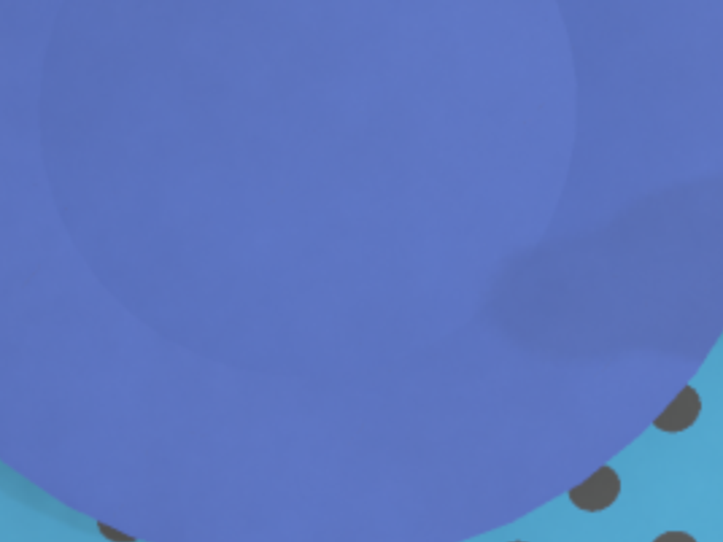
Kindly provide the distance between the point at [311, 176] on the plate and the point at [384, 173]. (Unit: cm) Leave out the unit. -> 1.9
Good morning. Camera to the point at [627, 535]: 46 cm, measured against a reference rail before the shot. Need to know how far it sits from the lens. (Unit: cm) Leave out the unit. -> 46
